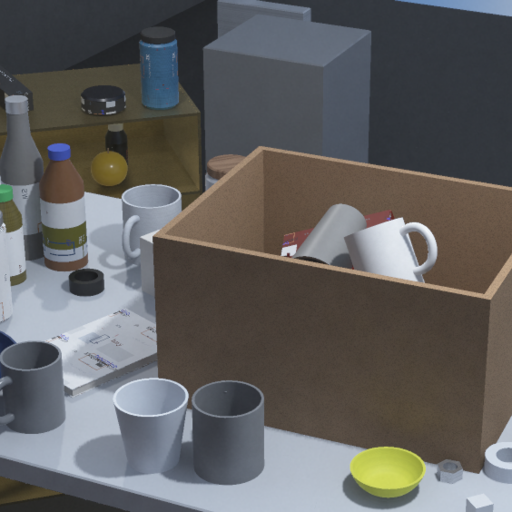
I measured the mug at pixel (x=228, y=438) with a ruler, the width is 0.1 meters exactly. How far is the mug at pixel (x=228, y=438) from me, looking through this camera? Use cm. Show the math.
True size = 10.0 cm (from the question)
Endpoints: (192, 432), (263, 432)
Size in the image = 263 - 192 = 71 px
Focal length ≈ 1580 px
Distance = focal length · true size / size in the image = 1580 · 10.0 / 71 = 222.5 cm
